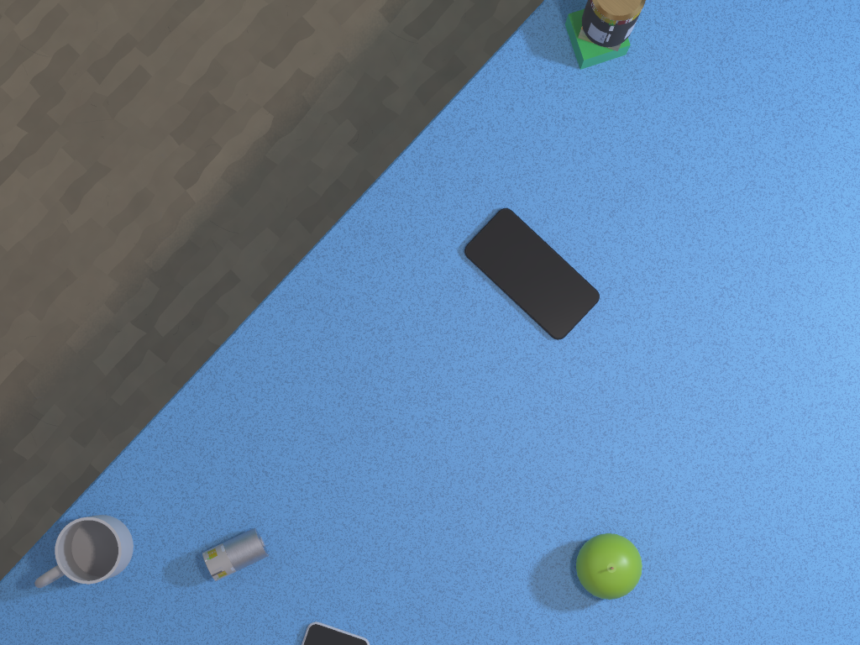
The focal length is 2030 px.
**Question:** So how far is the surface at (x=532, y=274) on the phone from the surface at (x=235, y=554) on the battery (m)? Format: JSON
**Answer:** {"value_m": 0.43}

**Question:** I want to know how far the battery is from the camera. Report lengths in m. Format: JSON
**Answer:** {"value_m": 2.11}

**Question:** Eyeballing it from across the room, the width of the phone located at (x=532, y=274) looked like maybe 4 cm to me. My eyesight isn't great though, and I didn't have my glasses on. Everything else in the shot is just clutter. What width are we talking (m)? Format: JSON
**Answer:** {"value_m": 0.07}

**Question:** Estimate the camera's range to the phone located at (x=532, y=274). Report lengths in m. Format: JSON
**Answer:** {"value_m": 2.15}

